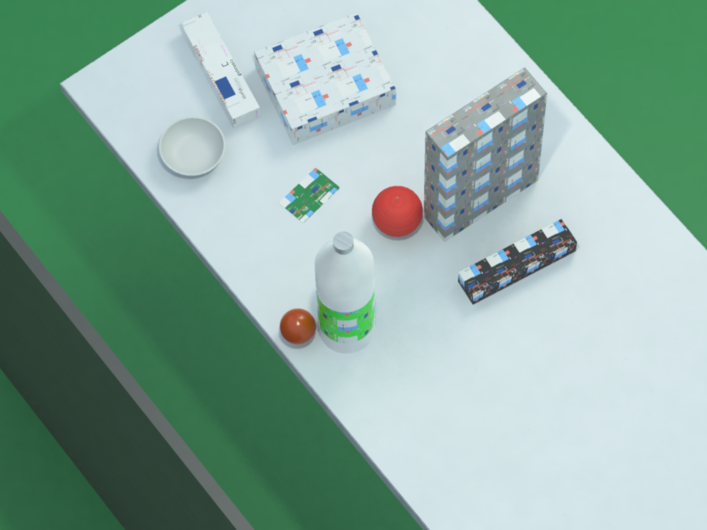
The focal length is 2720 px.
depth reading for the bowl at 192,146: 4.36 metres
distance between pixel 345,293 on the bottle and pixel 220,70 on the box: 0.56 metres
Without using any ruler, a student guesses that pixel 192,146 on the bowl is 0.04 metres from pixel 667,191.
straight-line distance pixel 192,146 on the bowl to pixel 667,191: 1.2 metres
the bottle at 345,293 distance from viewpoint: 4 metres
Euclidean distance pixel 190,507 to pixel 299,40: 0.78 metres
